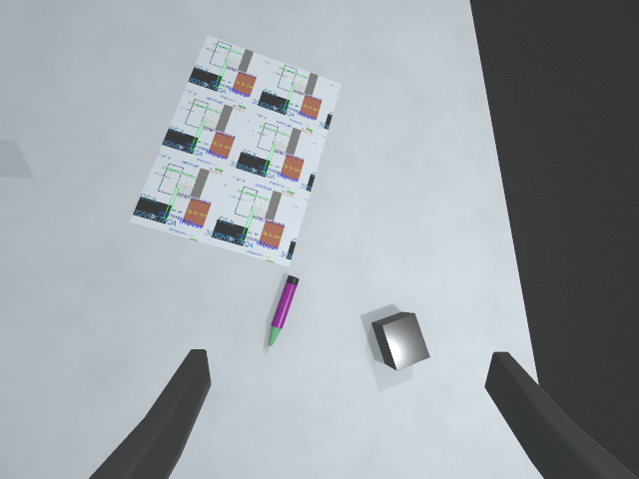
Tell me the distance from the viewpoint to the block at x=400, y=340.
38.4 cm
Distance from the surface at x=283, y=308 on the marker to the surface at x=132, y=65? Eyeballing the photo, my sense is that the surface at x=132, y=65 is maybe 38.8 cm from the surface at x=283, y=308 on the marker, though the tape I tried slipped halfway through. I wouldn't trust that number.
39.5 cm
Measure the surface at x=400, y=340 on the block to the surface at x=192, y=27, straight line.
52.9 cm
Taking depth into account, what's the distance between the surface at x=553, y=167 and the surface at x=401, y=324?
130.8 cm
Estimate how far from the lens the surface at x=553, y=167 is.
127.9 cm
